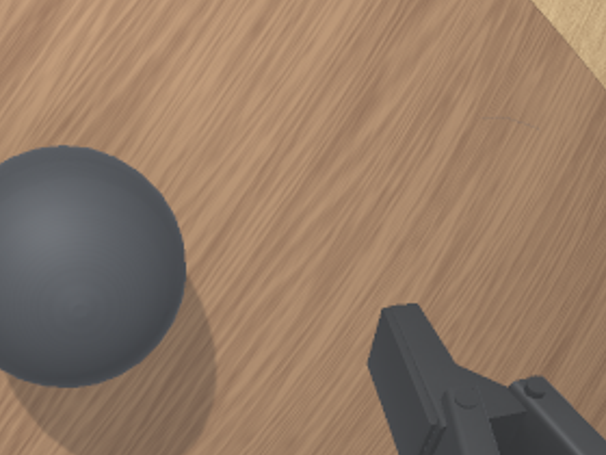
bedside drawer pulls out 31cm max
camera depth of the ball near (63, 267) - 15.1cm.
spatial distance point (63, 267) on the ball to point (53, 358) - 2.4cm.
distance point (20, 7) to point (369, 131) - 12.8cm.
